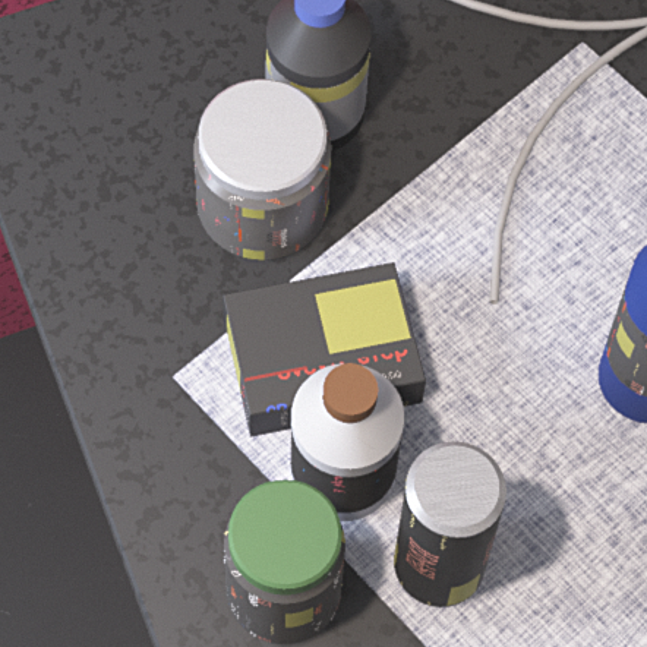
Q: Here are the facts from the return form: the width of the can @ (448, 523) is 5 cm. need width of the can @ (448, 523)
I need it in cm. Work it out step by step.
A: True size ≈ 5.0 cm, as given
So the width is 5.0 cm.
